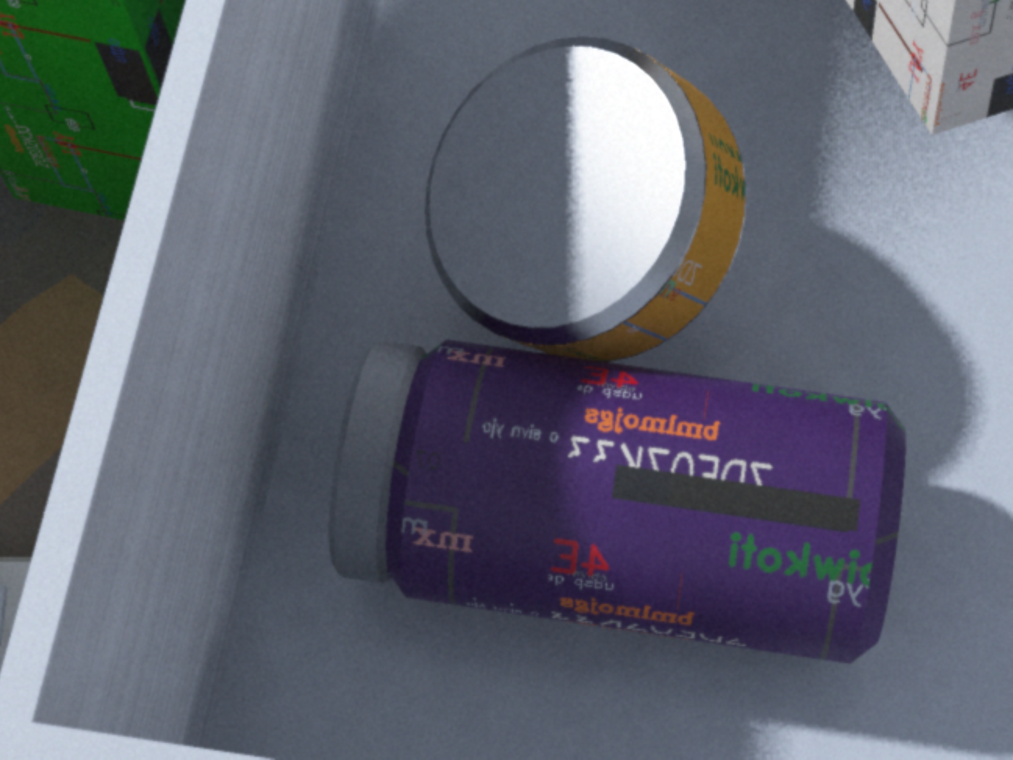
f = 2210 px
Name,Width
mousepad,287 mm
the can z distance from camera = 583 mm
